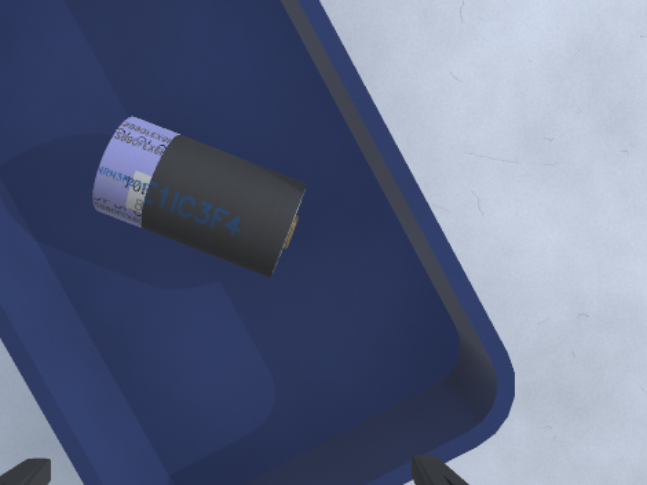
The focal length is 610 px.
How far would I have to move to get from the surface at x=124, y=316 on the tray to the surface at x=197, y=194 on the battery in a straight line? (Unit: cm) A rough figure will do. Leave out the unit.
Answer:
6
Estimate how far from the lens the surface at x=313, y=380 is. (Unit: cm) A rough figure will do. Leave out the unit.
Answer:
22
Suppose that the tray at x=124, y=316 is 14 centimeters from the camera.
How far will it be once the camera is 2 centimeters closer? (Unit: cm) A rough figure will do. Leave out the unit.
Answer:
12
